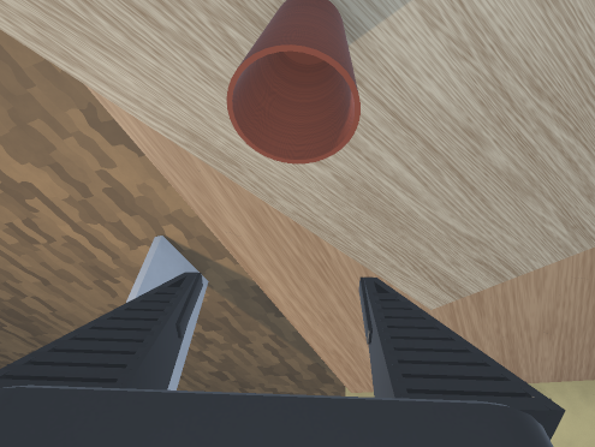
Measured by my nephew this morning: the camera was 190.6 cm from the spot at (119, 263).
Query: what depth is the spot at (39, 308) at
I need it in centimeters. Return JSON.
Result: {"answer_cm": 234.3}
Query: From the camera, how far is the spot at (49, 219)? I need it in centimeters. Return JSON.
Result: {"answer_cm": 170.1}
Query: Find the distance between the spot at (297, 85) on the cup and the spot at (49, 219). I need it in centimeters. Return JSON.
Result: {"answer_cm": 175.3}
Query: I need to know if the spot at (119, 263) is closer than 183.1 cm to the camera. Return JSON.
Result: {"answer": false}
